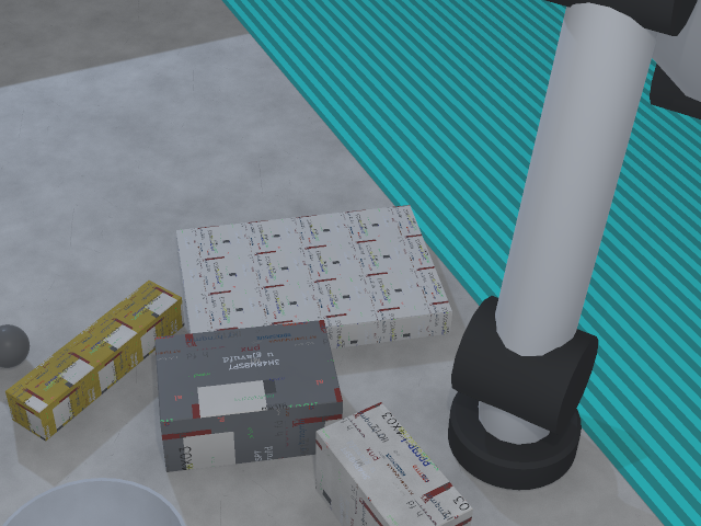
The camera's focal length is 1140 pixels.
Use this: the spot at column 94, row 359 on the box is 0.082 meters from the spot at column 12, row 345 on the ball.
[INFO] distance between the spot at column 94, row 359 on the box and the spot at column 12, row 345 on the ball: 0.082 meters
